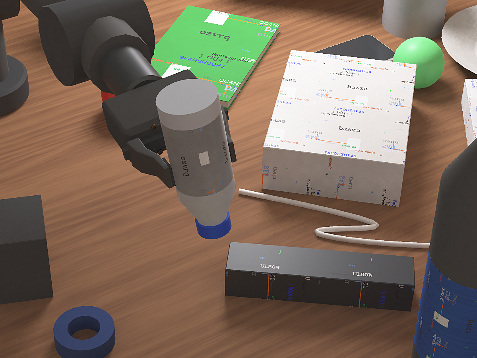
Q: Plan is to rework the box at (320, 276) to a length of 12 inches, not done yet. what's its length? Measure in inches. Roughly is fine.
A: Approximately 8 inches
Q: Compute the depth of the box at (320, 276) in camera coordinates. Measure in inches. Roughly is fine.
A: Approximately 44 inches
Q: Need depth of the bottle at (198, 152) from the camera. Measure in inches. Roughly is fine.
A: Approximately 35 inches
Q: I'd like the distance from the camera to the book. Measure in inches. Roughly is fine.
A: Approximately 59 inches
